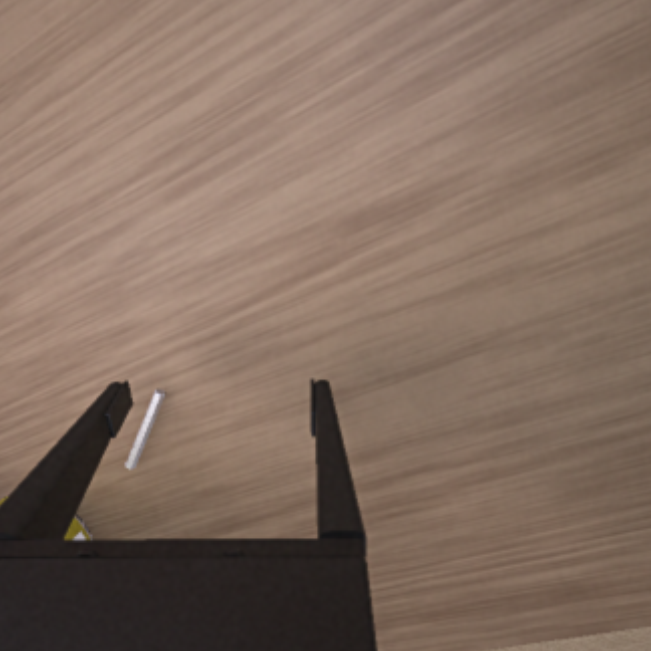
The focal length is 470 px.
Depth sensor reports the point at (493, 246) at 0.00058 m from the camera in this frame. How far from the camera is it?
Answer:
That 0.00058 m doesn't fit this picture. I'd estimate 0.17 m.
